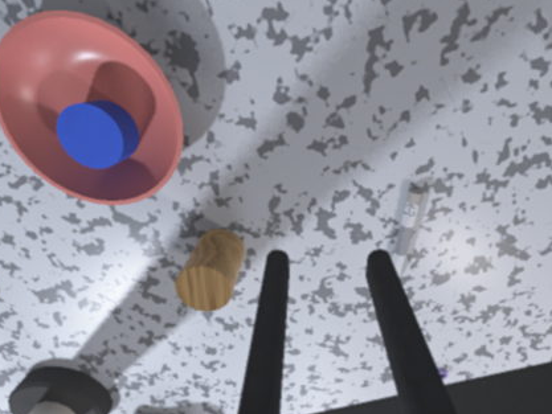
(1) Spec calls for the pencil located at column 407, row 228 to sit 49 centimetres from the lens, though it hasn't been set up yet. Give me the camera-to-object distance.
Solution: 22 centimetres
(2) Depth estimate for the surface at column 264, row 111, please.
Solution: 20.6 centimetres
